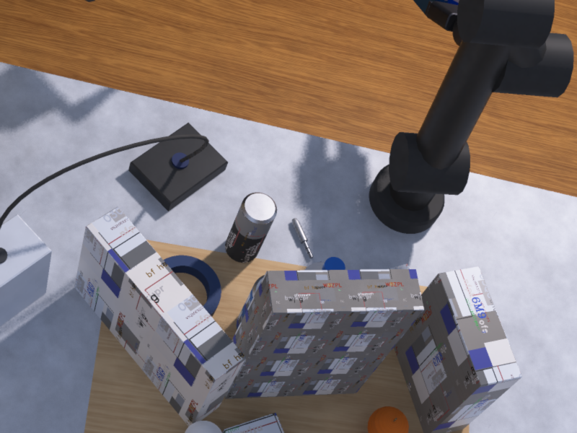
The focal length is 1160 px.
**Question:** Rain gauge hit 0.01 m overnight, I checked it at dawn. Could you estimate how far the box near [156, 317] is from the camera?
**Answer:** Approx. 1.51 m.

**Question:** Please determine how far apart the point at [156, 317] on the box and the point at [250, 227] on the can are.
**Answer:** Approx. 0.24 m.

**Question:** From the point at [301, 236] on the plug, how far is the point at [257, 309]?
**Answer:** Approx. 0.35 m.

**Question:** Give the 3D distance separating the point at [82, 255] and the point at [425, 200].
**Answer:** Approx. 0.56 m.

